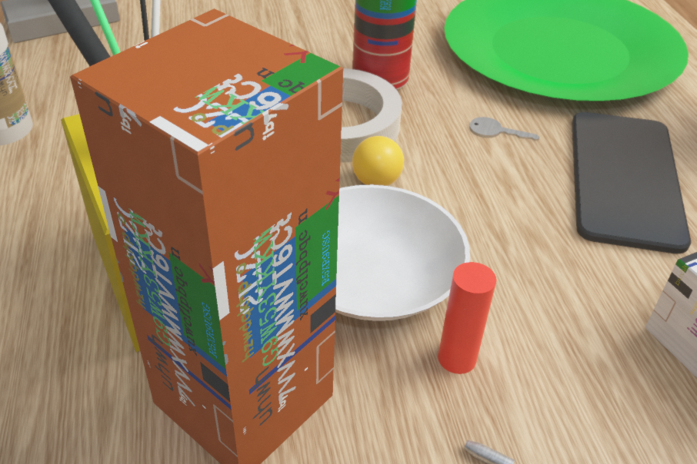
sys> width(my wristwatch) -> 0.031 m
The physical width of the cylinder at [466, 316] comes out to 0.023 m.
